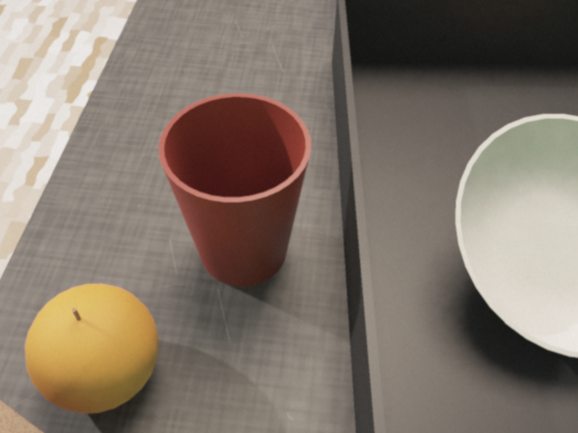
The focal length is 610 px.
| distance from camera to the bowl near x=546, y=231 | 42 cm |
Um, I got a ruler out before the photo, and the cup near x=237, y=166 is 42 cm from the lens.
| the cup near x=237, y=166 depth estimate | 42 cm |
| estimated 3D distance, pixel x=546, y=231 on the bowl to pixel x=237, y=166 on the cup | 22 cm |
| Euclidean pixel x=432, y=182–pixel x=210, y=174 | 18 cm |
